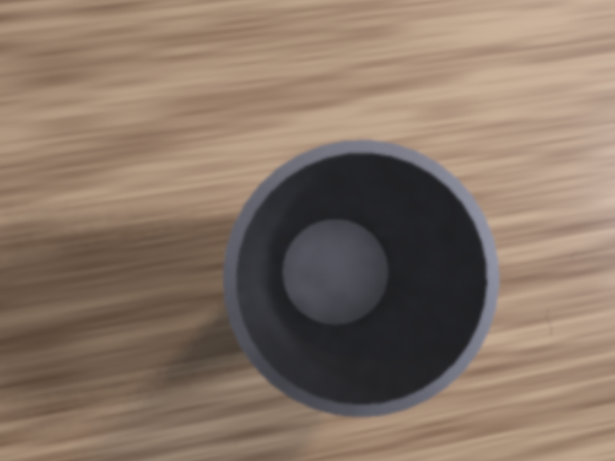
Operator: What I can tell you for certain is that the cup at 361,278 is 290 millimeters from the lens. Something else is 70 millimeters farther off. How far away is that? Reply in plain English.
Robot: That comes to 360 millimeters.
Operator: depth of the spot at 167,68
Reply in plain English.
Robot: The depth of the spot at 167,68 is 296 millimeters.
